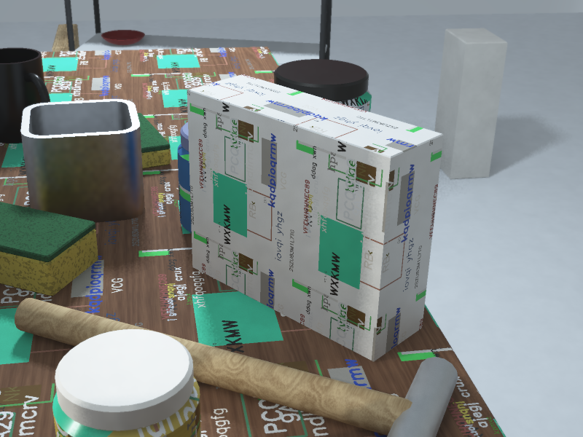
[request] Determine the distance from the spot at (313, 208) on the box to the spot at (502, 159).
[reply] Around 269.3 cm, point to point.
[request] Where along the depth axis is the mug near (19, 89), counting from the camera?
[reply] Around 93.6 cm.
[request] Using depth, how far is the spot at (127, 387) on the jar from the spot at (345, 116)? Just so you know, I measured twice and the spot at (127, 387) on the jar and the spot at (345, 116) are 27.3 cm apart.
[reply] Based on your figure, 27.3 cm.
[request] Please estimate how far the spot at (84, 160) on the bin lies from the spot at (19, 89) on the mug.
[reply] Straight line: 23.5 cm.
